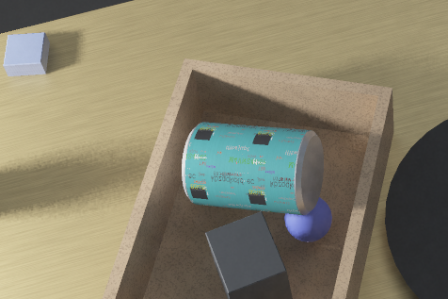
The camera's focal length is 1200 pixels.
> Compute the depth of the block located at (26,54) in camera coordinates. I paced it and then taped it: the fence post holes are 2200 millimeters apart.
Depth: 1230 millimeters.
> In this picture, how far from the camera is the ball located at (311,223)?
Roughly 1067 millimeters from the viewpoint.
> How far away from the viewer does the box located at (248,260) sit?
The depth is 1010 millimeters.
